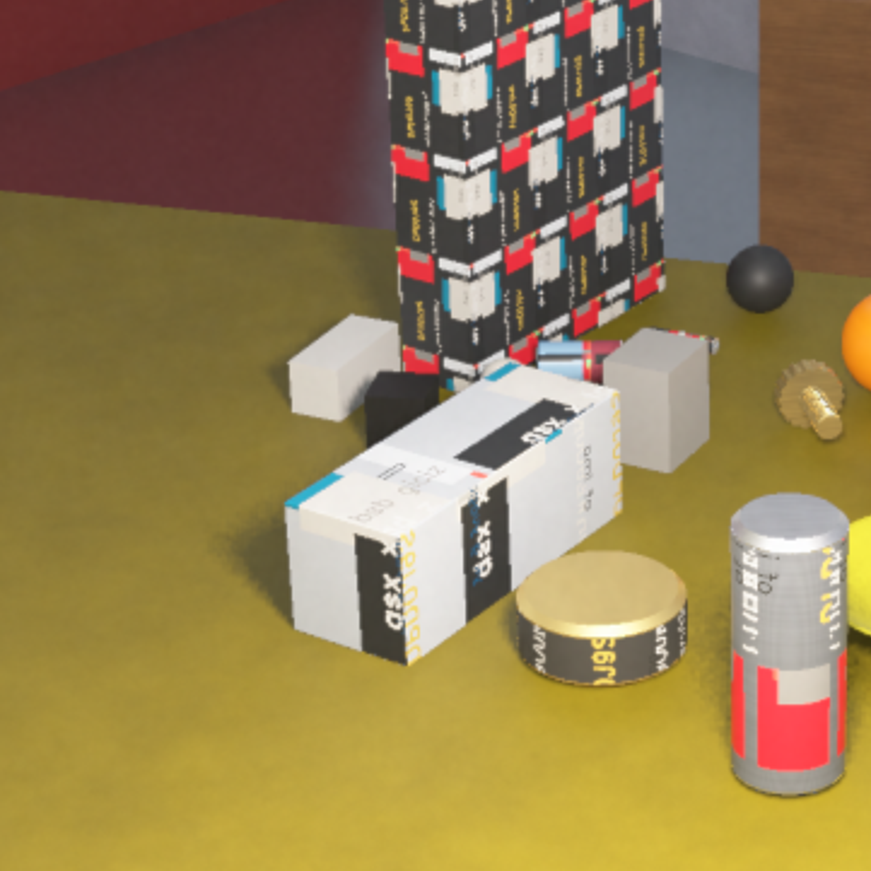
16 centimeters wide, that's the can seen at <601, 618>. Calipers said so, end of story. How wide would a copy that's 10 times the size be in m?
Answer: 1.6 m
